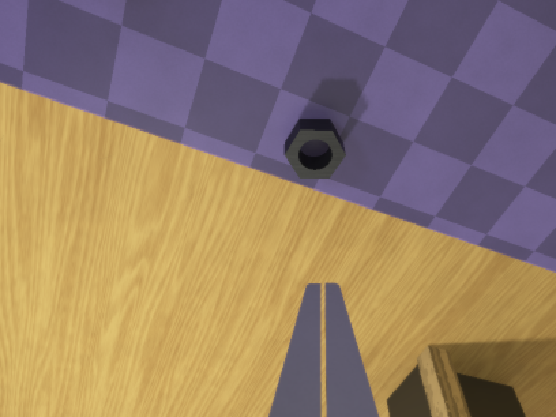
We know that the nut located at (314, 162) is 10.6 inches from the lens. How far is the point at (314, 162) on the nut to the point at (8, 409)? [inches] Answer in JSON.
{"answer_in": 78}
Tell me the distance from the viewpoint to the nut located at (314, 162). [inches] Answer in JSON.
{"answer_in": 10.6}
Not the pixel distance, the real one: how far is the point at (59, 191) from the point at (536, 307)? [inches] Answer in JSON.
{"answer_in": 57.6}
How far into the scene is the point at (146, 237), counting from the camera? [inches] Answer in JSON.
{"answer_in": 52.3}
